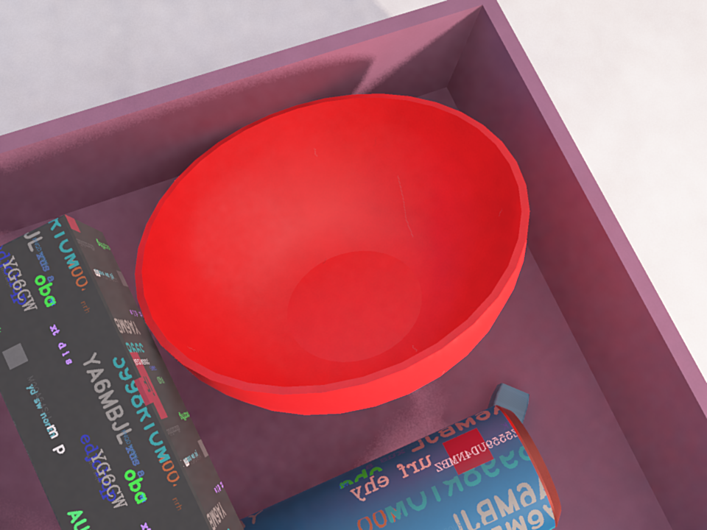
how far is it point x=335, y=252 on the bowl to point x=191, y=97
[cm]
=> ~10.4 centimeters
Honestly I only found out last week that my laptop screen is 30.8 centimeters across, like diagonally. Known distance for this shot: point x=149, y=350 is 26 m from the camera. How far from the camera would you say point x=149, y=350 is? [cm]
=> That 26 m doesn't fit this picture. I'd estimate 25.8 centimeters.
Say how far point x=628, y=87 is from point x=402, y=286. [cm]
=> ~19.8 centimeters
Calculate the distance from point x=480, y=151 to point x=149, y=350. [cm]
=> ~16.3 centimeters
